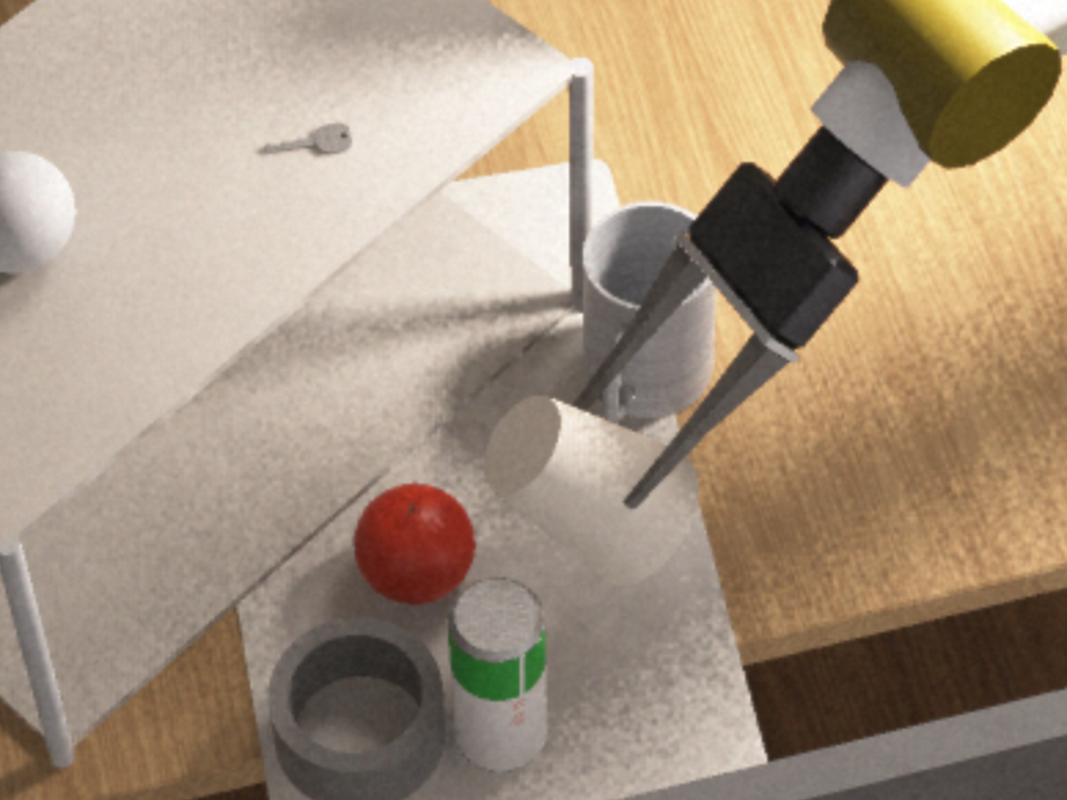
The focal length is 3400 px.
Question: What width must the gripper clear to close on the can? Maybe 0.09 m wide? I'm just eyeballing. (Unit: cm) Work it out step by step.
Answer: Depth ≈ 186.3 cm
Edge pixels: (453, 676), (546, 672)
Size in the image = sqrt((546 - 453)^2 + (676 - 672)^2) = 93 px
Physical size = depth * size in the image / focal length = 186.3 * 93 / 3400 = 5.1 cm
